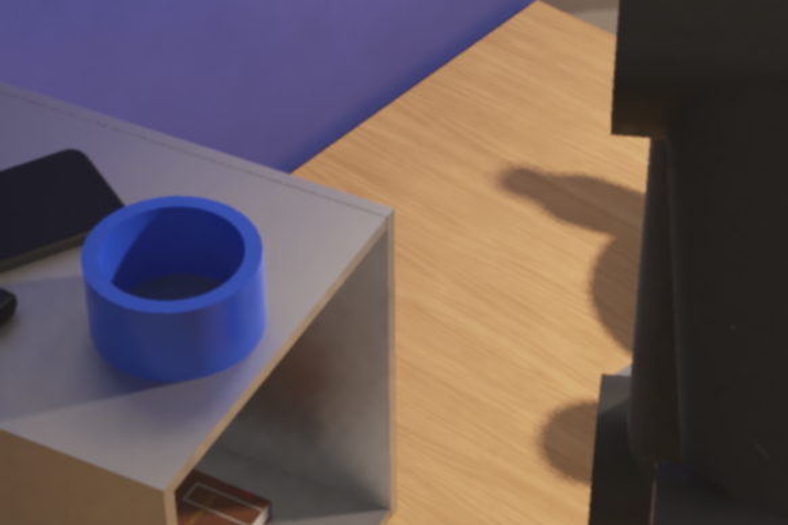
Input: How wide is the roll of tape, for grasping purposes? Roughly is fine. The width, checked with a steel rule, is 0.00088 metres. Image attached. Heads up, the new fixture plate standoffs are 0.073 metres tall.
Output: I think there's been a mix-up: it looks like 0.1 metres, not 0.00088 metres.
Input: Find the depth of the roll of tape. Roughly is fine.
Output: 1.2 metres
